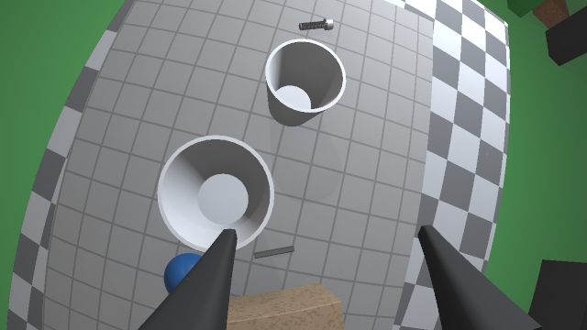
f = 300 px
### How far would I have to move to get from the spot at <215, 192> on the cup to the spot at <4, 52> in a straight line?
That's roughly 1659 mm.

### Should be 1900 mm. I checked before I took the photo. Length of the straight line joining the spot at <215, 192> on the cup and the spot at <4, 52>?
1900 mm, as you mentioned.

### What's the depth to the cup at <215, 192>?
The depth is 344 mm.

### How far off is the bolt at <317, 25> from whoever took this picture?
It's 395 mm away.

